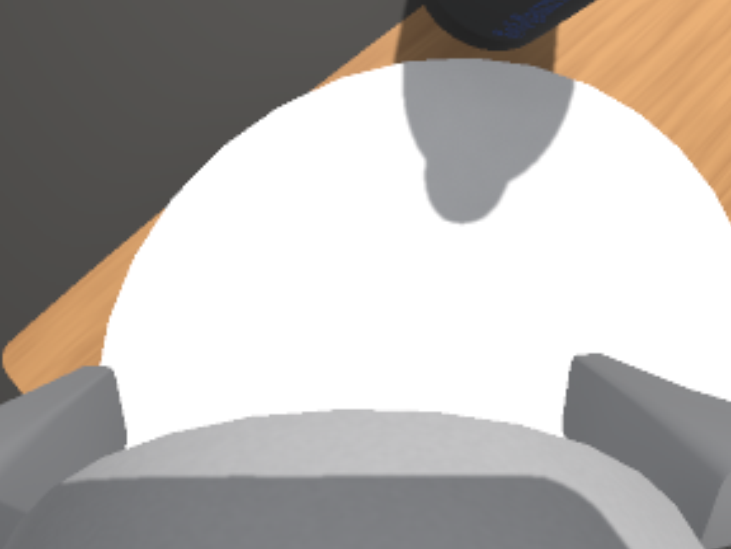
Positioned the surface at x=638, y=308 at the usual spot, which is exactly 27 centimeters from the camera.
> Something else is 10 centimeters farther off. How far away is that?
37 centimeters.
